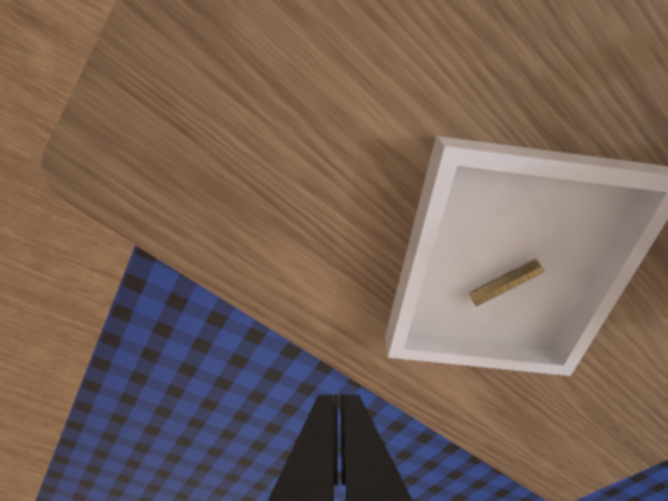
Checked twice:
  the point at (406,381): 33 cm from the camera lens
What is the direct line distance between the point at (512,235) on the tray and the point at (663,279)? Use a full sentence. Taking depth into account, the point at (512,235) on the tray and the point at (663,279) are 12.3 cm apart.
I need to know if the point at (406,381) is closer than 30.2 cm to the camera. No
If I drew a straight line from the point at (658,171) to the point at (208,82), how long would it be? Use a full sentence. The point at (658,171) and the point at (208,82) are 25.6 cm apart.
